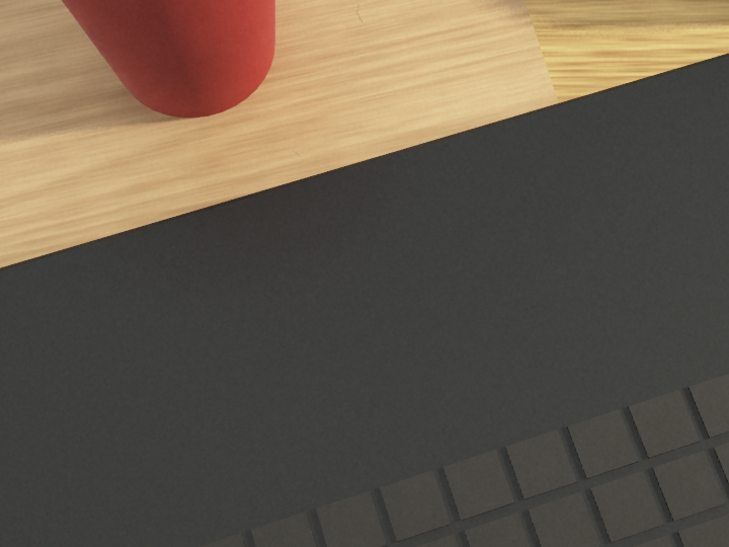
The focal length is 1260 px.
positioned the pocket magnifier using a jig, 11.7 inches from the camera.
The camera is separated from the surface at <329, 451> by 14.4 inches.
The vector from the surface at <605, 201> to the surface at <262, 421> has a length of 4.9 inches.
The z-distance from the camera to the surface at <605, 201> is 15.3 inches.
